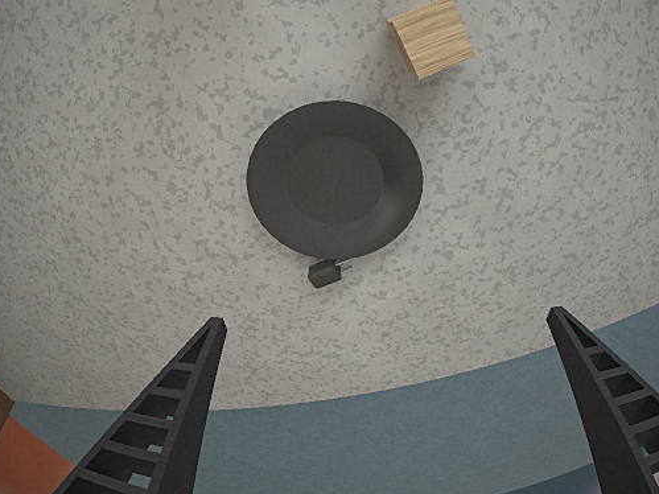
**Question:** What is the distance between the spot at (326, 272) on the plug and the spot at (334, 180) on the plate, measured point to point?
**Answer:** 10.5 cm

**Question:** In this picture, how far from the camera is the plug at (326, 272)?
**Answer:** 40.7 cm

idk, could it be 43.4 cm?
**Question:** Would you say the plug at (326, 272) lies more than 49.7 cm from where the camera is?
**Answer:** no

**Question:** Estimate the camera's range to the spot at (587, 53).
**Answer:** 26.8 cm

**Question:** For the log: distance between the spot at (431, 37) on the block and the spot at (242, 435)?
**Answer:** 244.6 cm

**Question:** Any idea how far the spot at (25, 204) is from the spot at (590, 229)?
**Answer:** 76.9 cm

